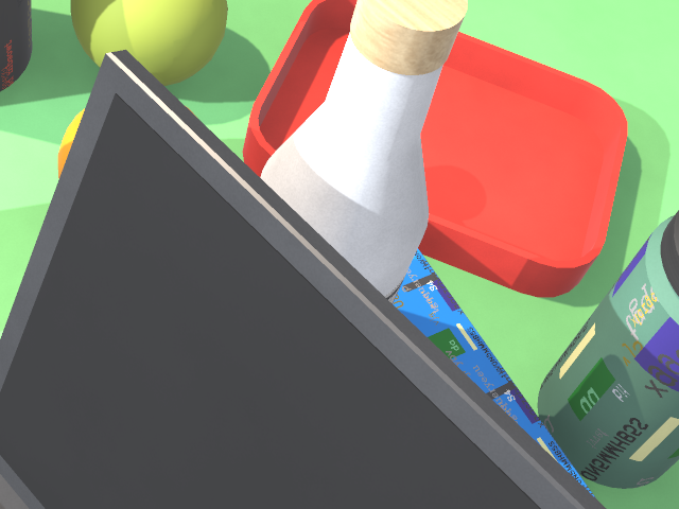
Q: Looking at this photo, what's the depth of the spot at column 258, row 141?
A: Its depth is about 531 mm.
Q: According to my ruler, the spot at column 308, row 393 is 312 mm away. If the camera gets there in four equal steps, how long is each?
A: Going by the figure you gave, it's 78 mm.
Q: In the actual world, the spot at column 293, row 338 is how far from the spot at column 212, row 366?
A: Straight line: 36 mm.
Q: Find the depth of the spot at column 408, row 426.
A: It's 293 mm away.
